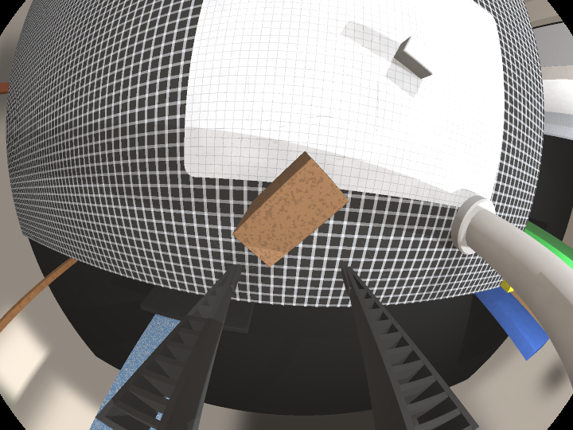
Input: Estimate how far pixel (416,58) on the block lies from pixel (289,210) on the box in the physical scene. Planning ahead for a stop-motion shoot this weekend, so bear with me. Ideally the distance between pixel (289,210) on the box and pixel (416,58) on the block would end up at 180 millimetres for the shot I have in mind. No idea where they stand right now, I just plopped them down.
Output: approx. 206 millimetres
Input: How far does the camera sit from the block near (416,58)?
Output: approx. 144 millimetres
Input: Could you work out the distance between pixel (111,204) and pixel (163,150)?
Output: approx. 137 millimetres
